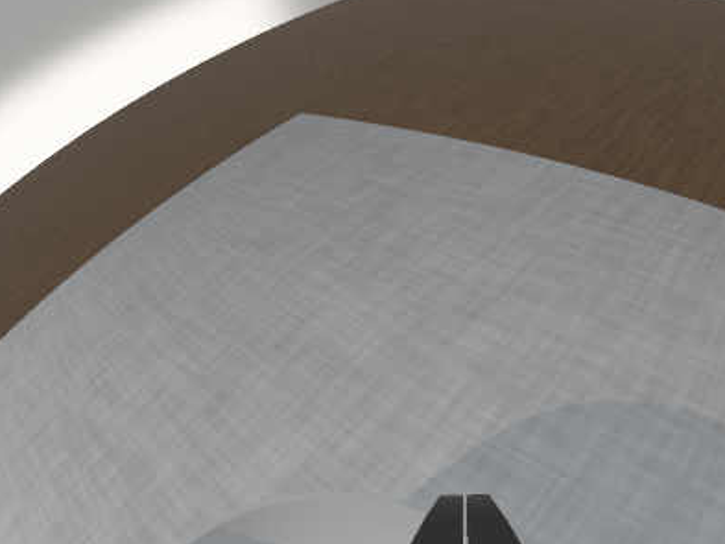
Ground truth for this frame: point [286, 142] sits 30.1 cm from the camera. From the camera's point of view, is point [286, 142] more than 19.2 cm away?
Yes
